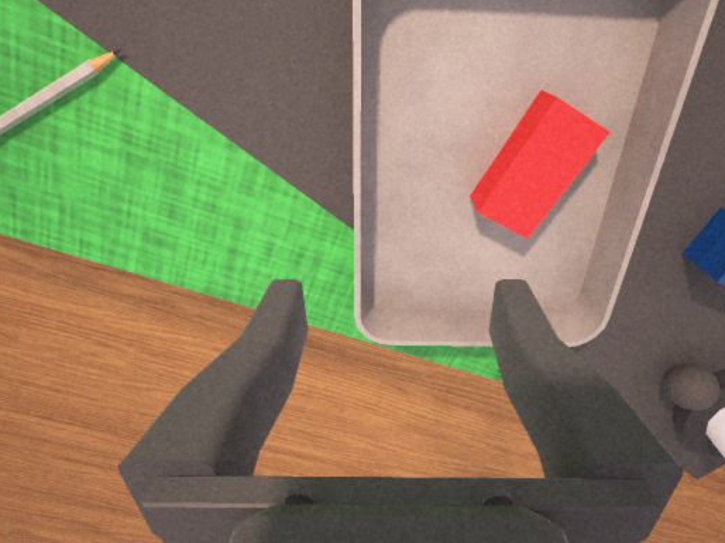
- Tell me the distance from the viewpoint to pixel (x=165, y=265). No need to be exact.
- Close to 0.32 m.
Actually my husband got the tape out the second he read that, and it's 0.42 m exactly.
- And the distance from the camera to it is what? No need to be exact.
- That's 0.42 m.
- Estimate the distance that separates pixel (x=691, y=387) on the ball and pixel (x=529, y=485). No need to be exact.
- It comes to 0.44 m.
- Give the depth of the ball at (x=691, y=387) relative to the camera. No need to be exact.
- It's 0.42 m away.
